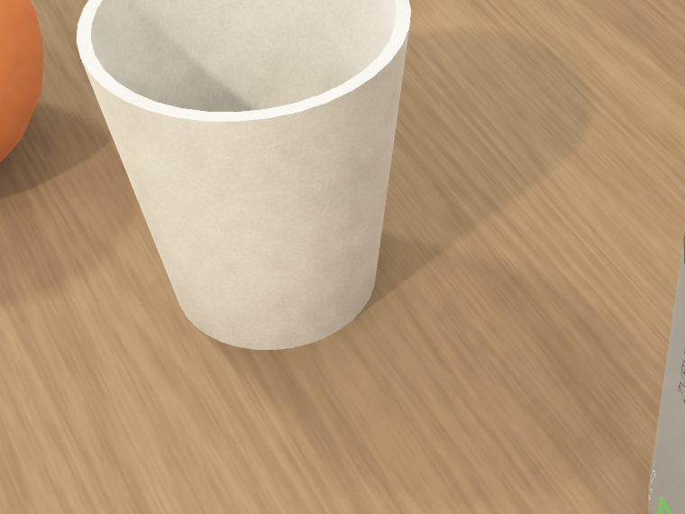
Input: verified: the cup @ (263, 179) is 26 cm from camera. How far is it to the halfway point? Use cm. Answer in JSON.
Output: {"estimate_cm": 13}
